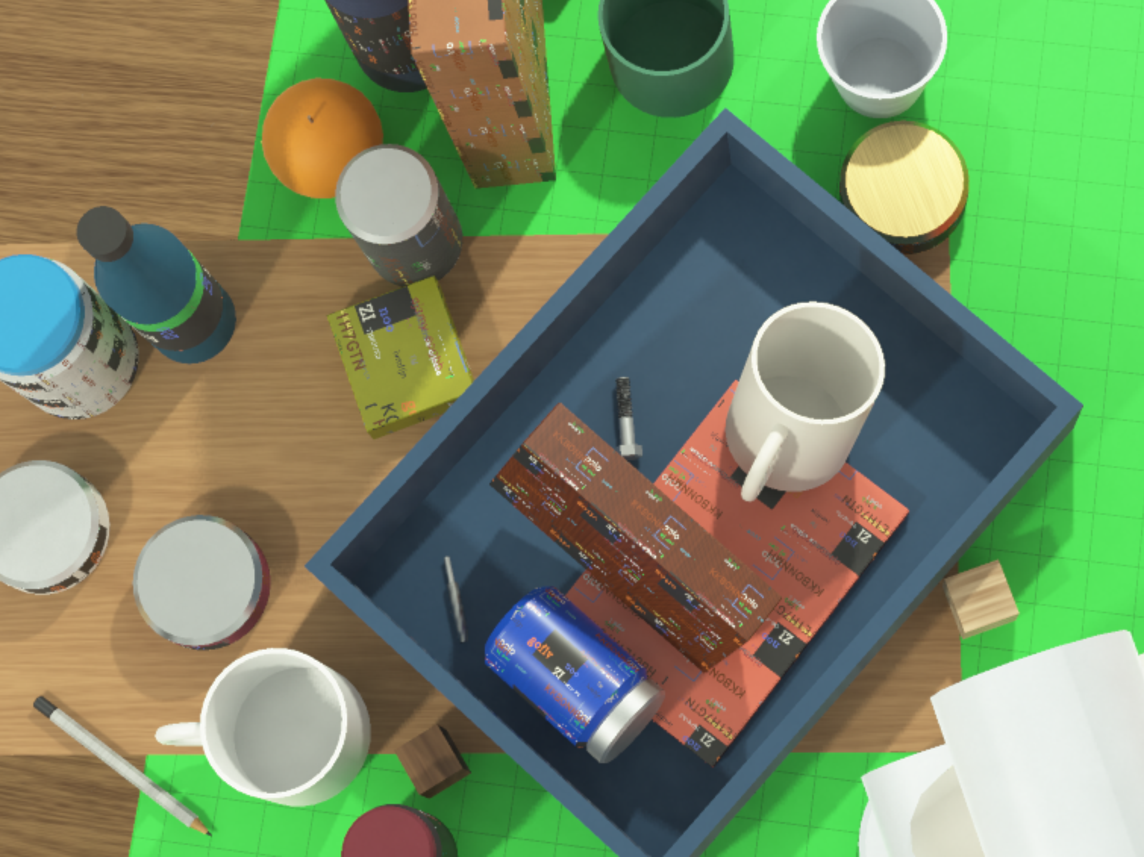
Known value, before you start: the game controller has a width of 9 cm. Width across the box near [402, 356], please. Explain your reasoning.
Distance from the camera ≈ 177.0 cm
Edges: (348, 377), (458, 337)
Size in pixels = sqrt((458 - 348)^2 + (377 - 337)^2) = 117 px
Focal length ≈ 2690 px
Physical size = distance from the camera * size in pixels / focal length = 177.0 * 117 / 2690 = 7.7 cm
